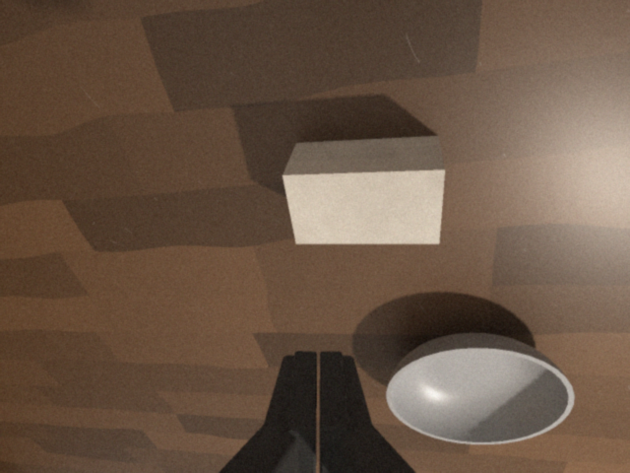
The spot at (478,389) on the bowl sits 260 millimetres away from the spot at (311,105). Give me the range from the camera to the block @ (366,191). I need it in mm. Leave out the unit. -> 190
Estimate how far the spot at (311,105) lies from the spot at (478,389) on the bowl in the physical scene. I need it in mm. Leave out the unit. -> 260
